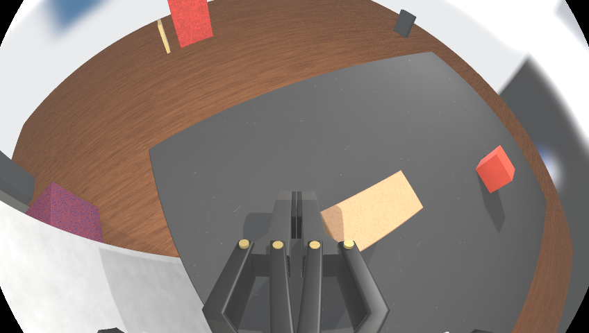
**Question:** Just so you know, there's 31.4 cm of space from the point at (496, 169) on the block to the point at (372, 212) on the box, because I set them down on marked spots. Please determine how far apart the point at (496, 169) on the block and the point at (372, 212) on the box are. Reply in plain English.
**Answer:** 31.4 cm

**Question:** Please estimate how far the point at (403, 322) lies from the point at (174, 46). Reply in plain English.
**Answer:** It comes to 284.7 cm.

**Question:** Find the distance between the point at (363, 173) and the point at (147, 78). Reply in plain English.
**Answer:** 223.6 cm

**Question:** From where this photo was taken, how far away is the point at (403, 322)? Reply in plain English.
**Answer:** 15.7 cm from the camera.

